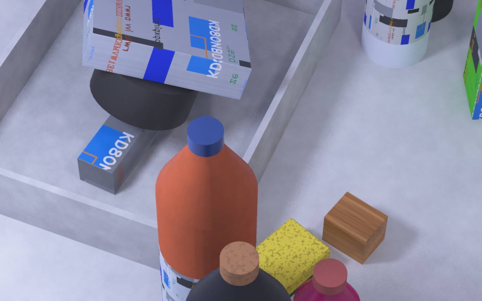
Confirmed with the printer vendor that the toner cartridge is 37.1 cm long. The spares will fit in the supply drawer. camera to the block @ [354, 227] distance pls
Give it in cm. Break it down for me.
True size ≈ 6.5 cm
Opposite edges: (329, 211), (380, 243)
Size in the image = sqrt((380 - 329)^2 + (243 - 211)^2) = 60 px
Focal length ≈ 1390 px
Depth = focal length * true size / size in the image = 1390 * 6.5 / 60 = 150.6 cm
